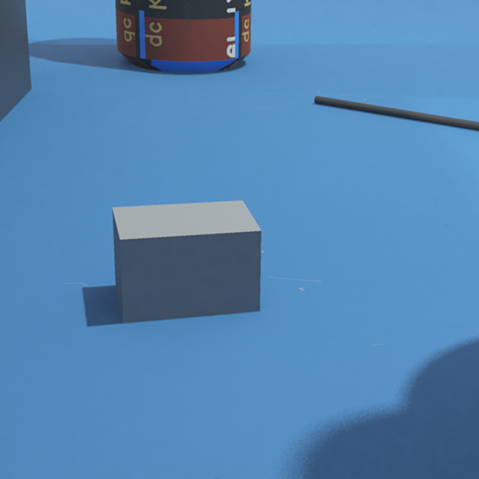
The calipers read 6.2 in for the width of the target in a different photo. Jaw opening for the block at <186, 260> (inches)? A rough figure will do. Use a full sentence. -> In reality, the block at <186, 260> is 1 in wide.
